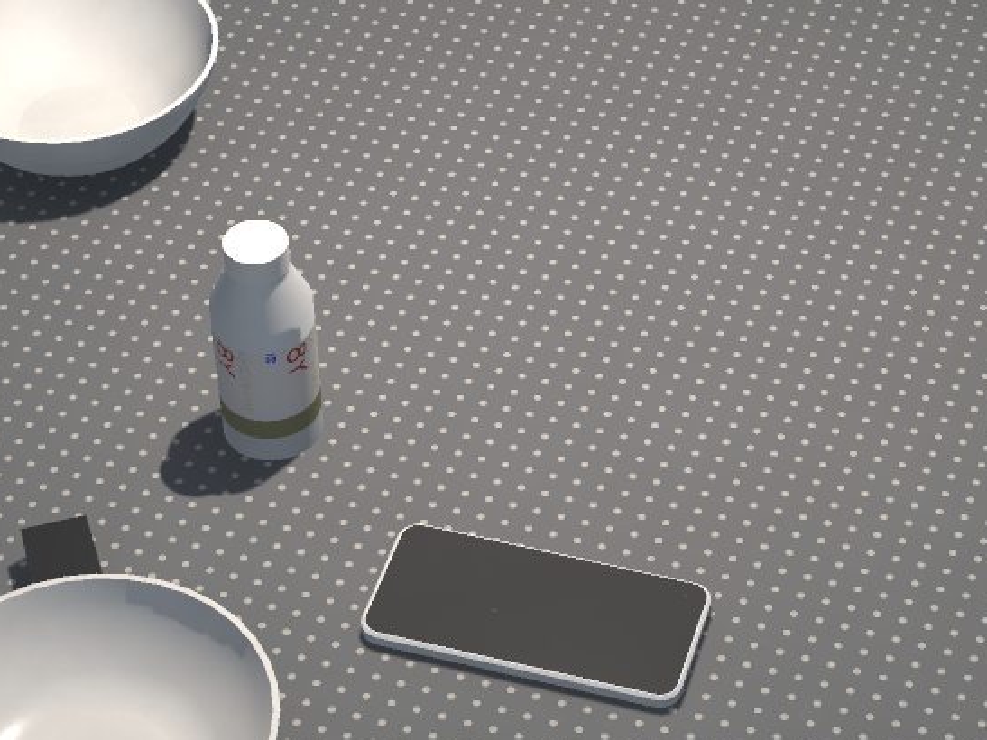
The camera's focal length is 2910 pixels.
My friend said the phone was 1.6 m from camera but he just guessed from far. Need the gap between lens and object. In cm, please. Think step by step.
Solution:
Real size ≈ 14.9 cm
Edges: (379, 578), (694, 649)
Apparent size = √((694 - 379)² + (649 - 578)²) = 323 px
Depth = focal length × real size / apparent size = 2910 × 14.9 / 323 = 134.2 cm
